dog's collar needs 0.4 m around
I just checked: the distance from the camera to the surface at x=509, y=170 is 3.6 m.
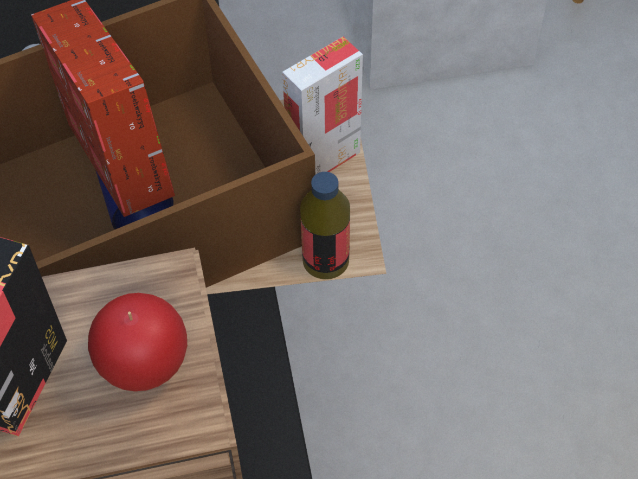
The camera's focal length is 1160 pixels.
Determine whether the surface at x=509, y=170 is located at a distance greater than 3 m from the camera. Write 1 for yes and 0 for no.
1

